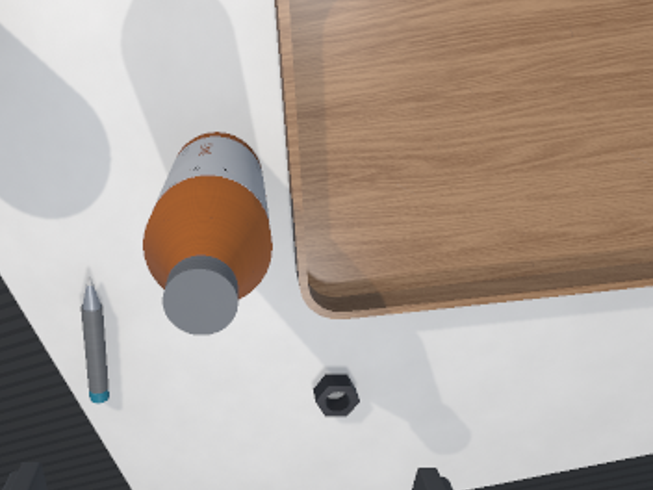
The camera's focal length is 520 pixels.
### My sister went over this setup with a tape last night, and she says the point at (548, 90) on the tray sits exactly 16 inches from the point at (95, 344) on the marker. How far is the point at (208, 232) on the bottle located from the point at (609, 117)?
13 inches.

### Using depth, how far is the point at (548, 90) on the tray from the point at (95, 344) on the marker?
16 inches.

